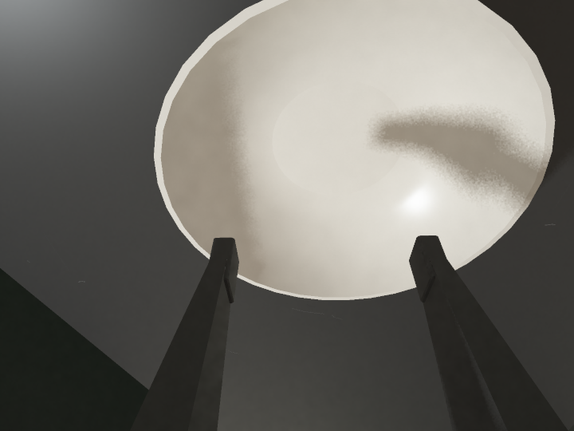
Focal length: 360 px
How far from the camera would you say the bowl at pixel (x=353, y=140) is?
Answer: I'd estimate 196mm.
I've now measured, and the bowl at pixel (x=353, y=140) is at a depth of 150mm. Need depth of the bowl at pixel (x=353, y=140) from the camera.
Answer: That's 150mm.
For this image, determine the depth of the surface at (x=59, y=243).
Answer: 208mm from the camera.
